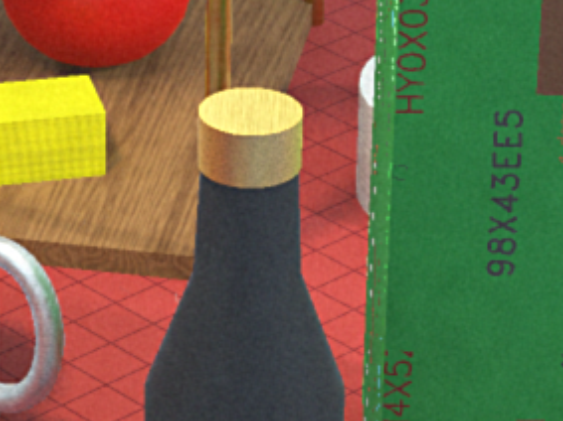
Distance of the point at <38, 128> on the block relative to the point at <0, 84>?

approximately 3.4 centimetres

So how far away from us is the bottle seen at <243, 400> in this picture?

approximately 112.4 centimetres

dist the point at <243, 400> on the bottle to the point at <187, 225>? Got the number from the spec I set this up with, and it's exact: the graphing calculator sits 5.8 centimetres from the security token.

approximately 38.5 centimetres

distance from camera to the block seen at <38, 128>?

approximately 152.2 centimetres

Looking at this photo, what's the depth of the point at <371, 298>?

approximately 133.8 centimetres

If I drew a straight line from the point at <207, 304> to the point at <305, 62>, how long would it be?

approximately 54.3 centimetres

